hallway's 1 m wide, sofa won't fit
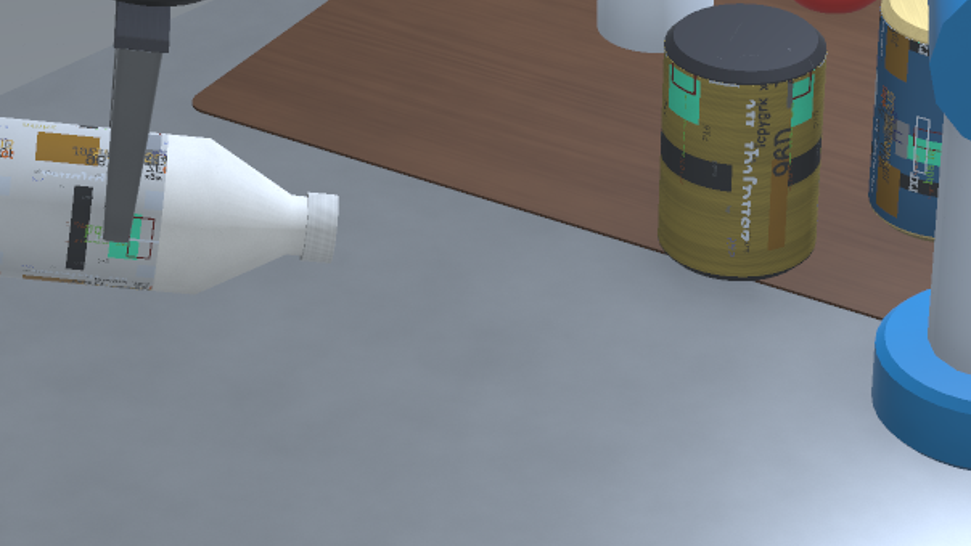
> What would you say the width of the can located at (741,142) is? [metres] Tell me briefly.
The can located at (741,142): about 0.07 m.
